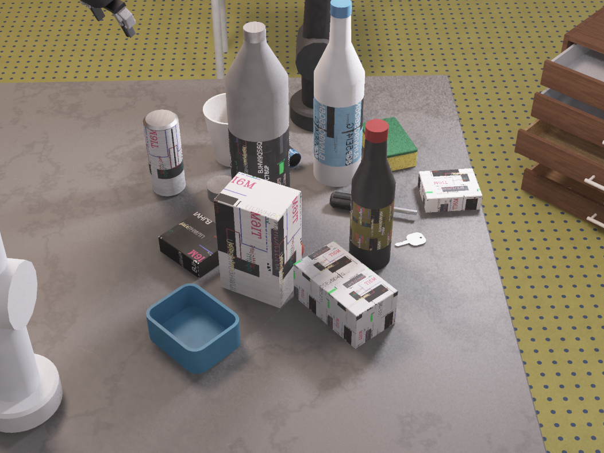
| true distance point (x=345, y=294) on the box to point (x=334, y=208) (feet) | 0.8 |
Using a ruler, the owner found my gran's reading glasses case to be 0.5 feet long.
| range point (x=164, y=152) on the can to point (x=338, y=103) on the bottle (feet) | 0.9 |
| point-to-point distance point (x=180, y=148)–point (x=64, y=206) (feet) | 0.7 |
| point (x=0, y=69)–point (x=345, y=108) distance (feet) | 8.2 |
